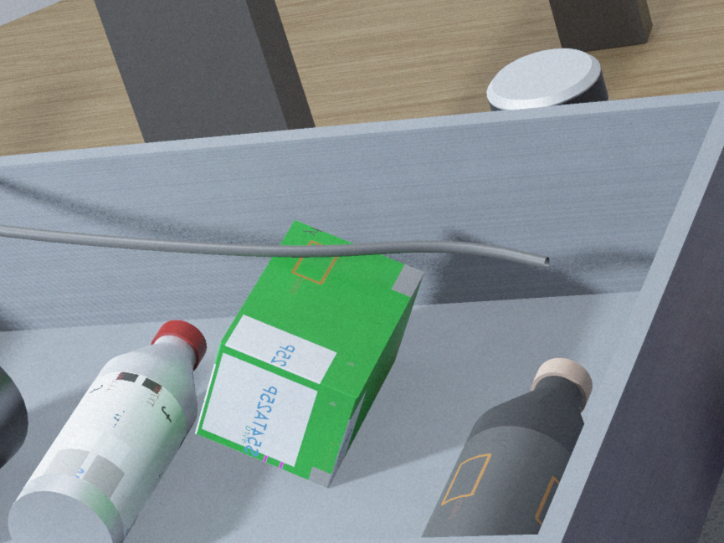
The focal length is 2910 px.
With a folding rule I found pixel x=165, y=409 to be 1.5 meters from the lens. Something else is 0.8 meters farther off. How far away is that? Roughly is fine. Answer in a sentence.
That comes to 2.3 meters.
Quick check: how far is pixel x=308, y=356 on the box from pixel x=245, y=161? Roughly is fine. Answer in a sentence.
It comes to 0.2 meters.
